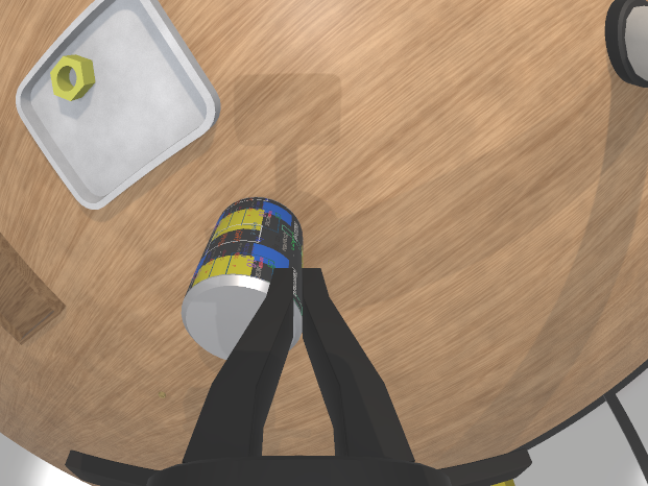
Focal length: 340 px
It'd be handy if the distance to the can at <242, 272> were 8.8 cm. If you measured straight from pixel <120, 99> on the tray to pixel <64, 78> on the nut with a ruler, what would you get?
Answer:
5.5 cm
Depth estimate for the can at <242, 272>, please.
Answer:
17.7 cm
